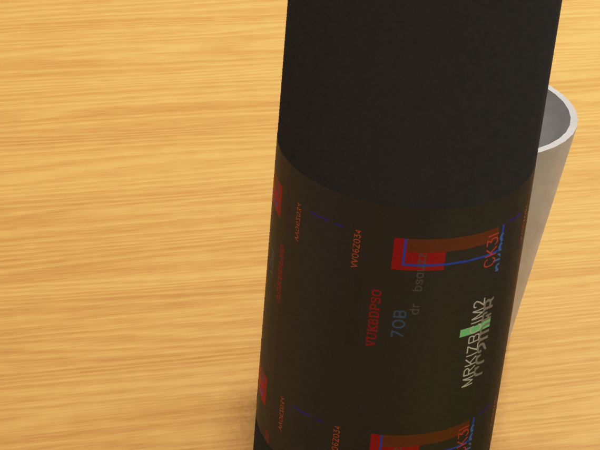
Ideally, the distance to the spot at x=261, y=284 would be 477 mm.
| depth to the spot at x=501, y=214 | 570 mm |
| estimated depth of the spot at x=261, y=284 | 800 mm |
